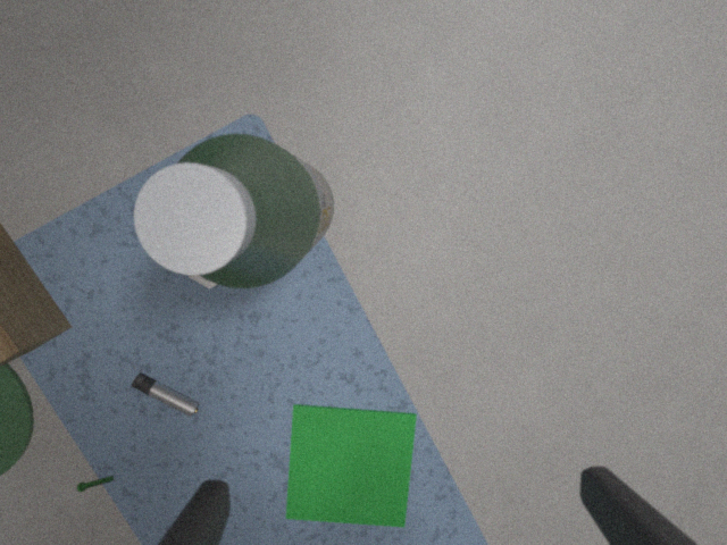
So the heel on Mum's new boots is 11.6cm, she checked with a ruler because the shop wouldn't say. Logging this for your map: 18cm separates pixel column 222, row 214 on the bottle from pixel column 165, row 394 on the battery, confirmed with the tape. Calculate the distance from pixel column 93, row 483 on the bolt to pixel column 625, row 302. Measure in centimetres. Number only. 29.1
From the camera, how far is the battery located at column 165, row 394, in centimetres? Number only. 25.2
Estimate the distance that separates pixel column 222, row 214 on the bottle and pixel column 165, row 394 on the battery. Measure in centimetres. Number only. 18
